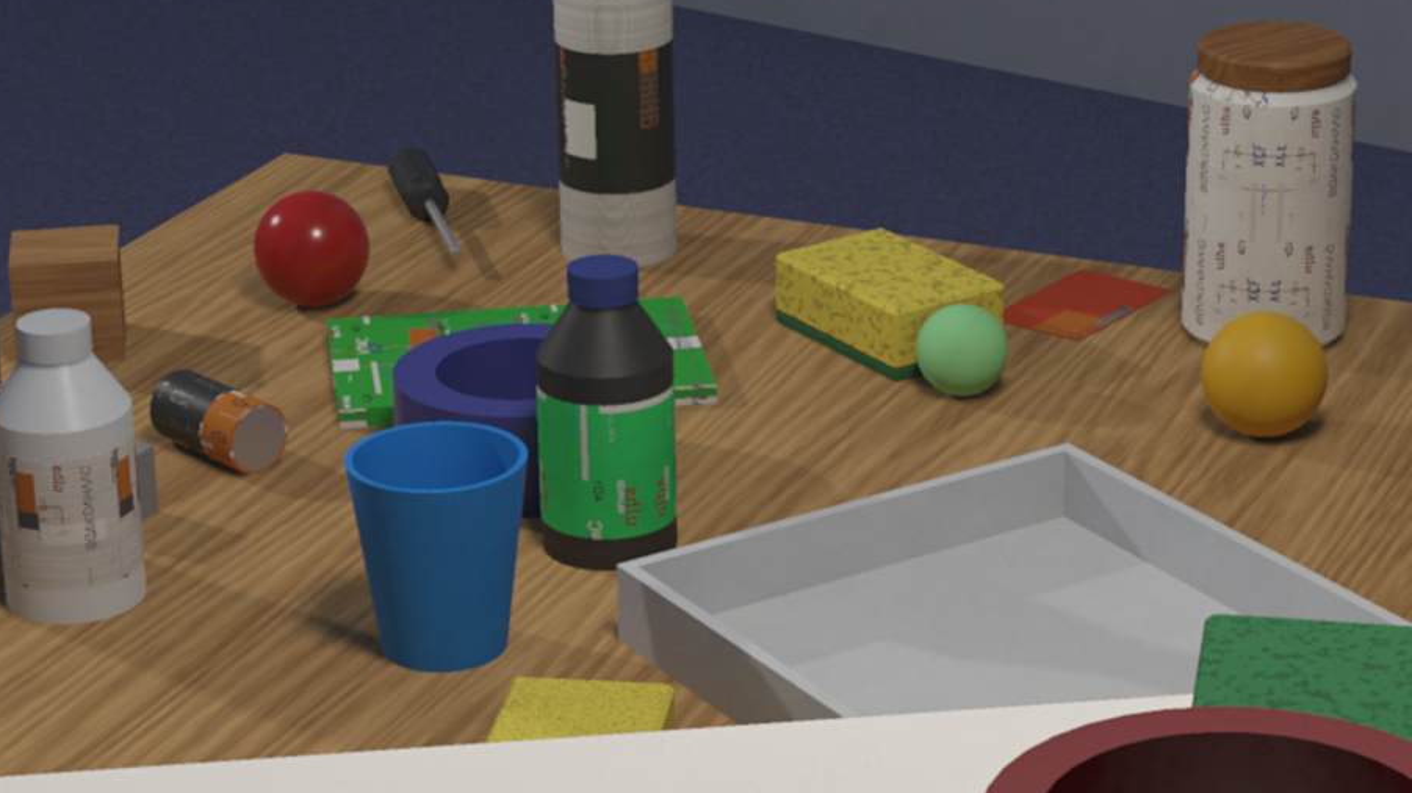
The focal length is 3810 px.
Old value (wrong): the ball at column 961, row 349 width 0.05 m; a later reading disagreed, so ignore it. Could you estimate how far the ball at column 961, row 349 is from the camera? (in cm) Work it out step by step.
Real span ≈ 4.1 cm
Edges: (918, 349), (1007, 349)
Apparent span = 1007 - 918 = 89 px
Distance from the camera = focal length · real span / apparent span = 3810 · 4.1 / 89 = 175.5 cm
